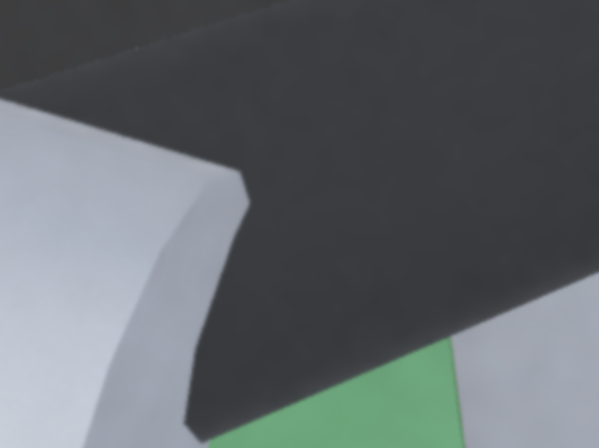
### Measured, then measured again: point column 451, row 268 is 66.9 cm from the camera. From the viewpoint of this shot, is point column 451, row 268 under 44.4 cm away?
no

